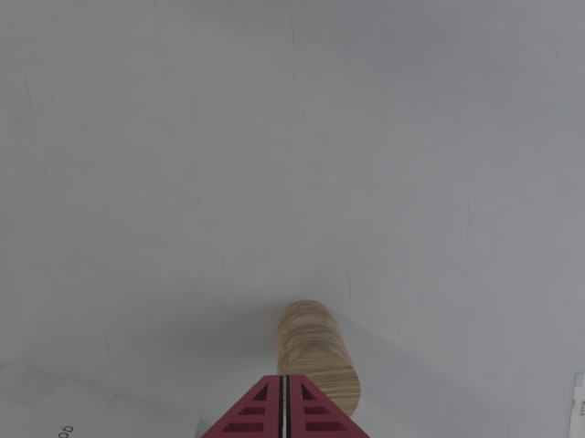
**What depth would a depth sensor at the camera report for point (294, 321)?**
about 24.1 centimeters

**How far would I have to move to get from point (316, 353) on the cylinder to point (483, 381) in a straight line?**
about 15.4 centimeters

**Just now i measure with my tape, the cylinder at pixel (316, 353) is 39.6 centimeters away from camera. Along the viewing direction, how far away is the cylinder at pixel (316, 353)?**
39.6 centimeters

